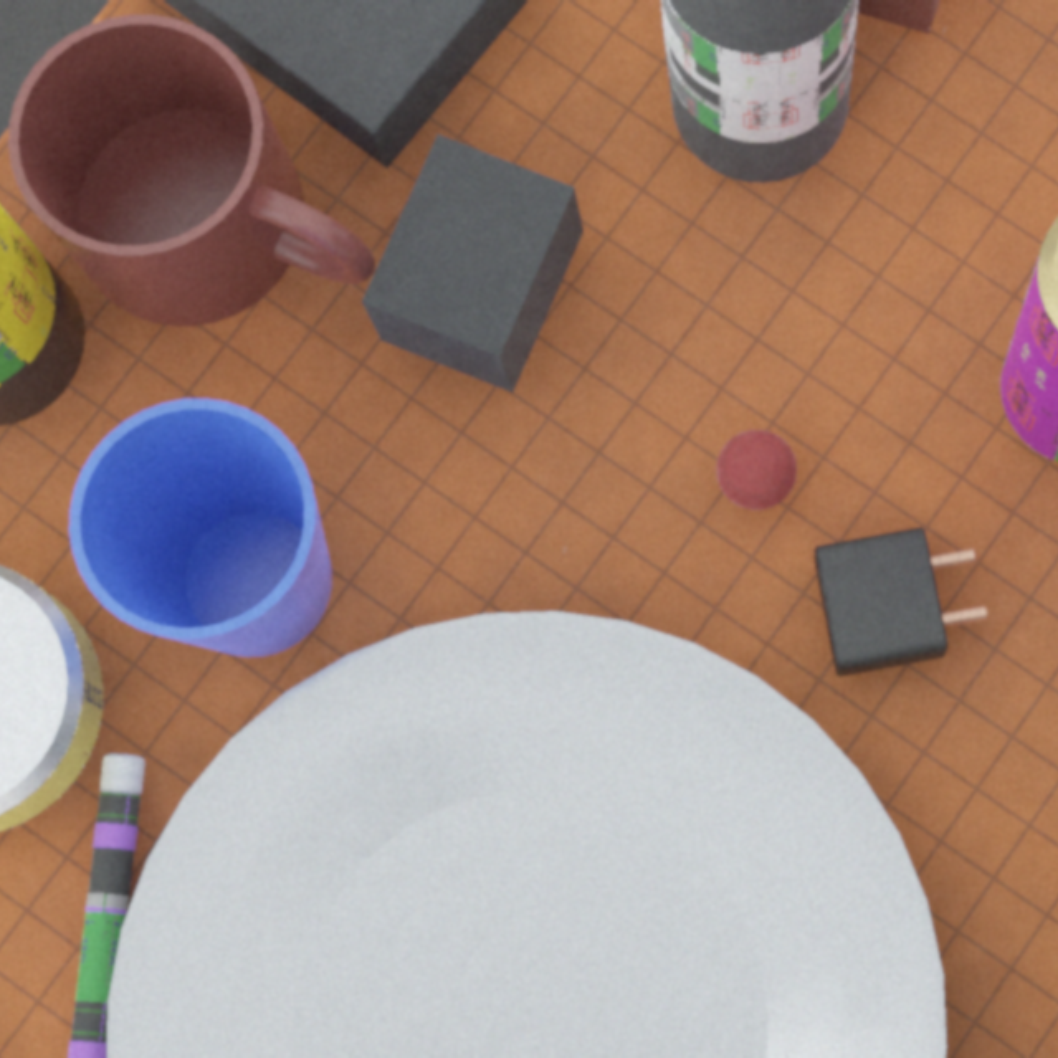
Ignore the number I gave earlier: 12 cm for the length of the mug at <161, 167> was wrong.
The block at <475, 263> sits 86.1 cm from the camera.
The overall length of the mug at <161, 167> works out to 10.5 cm.
